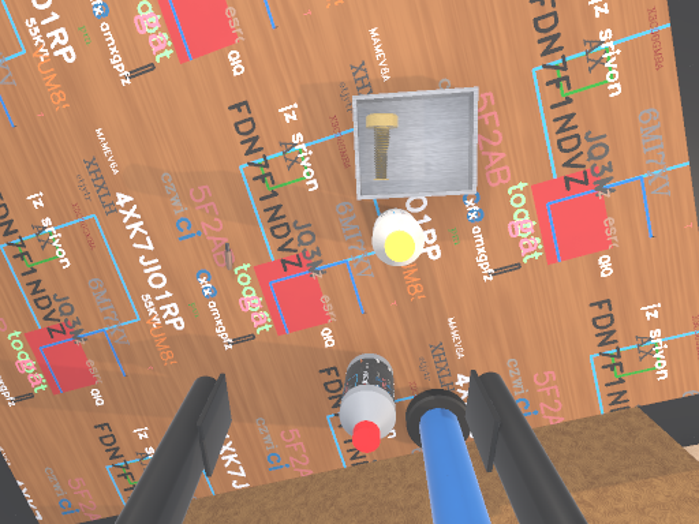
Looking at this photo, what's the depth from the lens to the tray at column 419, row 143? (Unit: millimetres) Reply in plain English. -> In camera coordinates, the tray at column 419, row 143 has a depth of 479 millimeters.
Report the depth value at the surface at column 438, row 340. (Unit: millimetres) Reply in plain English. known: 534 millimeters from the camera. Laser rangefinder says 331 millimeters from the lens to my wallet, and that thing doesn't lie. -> The depth of the surface at column 438, row 340 is 534 millimeters.
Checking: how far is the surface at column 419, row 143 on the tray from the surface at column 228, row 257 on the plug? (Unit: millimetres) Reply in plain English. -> Straight-line distance, the surface at column 419, row 143 on the tray to the surface at column 228, row 257 on the plug: 288 millimeters.
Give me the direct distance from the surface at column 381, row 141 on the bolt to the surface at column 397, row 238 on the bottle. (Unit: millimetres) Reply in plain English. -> A straight line from the surface at column 381, row 141 on the bolt to the surface at column 397, row 238 on the bottle would be 139 millimeters long.
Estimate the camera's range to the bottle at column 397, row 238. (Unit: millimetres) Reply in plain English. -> The distance between the lens and the bottle at column 397, row 238 is 383 millimeters.
